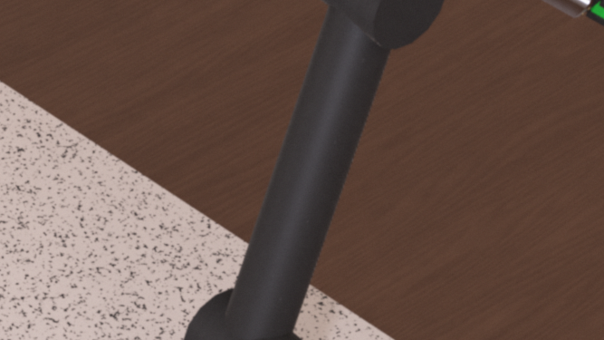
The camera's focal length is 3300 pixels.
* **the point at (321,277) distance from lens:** 4.4 metres
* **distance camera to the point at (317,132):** 2.5 metres
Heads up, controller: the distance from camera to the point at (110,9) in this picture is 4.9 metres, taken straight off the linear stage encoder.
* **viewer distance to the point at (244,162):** 4.6 metres
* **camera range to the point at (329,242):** 4.5 metres
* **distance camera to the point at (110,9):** 4.9 metres
